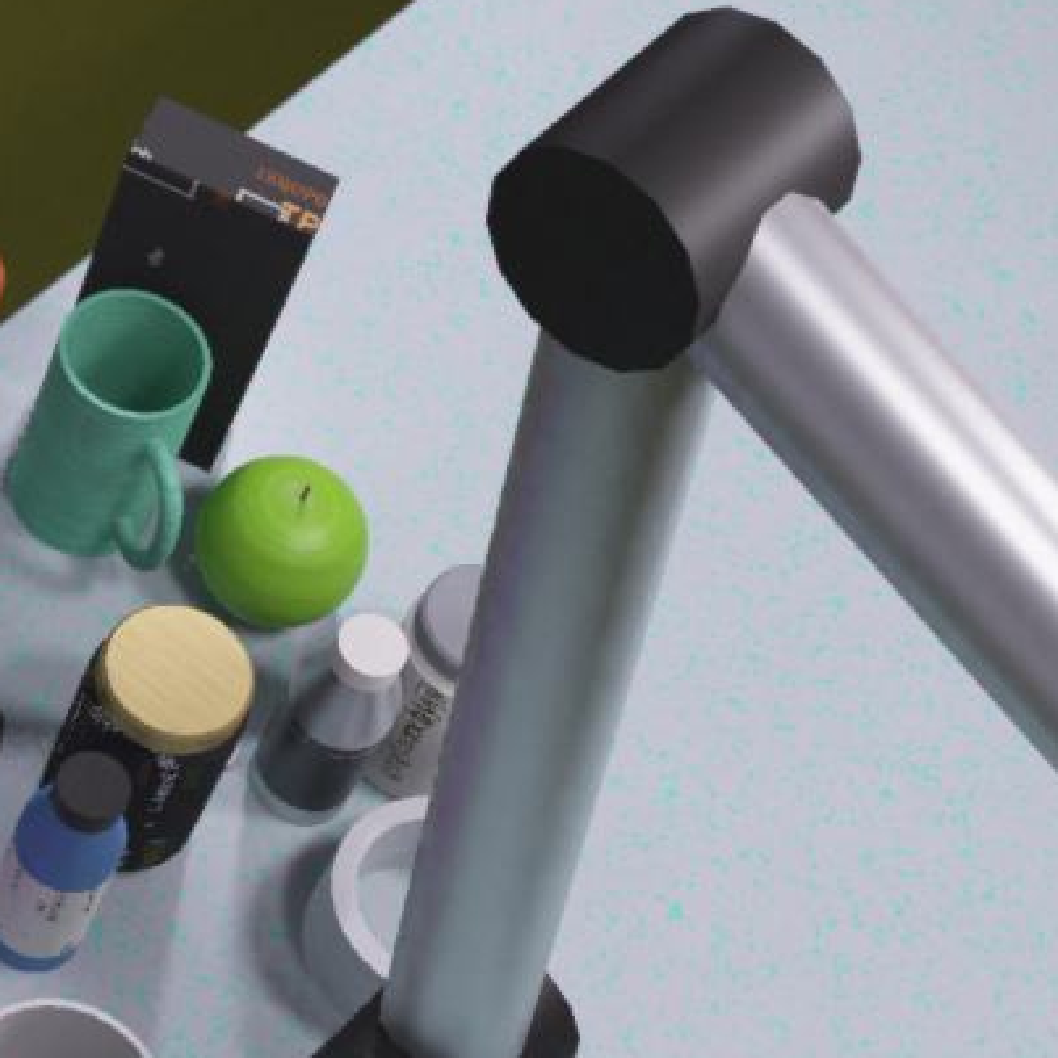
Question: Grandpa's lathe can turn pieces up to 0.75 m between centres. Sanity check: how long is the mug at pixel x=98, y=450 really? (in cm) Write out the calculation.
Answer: Depth ≈ 162.8 cm
Edge pixels: (82, 554), (143, 291)
Apparent size = sqrt((143 - 82)^2 + (554 - 291)^2) = 270 px
Focal length ≈ 3690 px
True size = depth * apparent size / focal length = 162.8 * 270 / 3690 = 11.9 cm
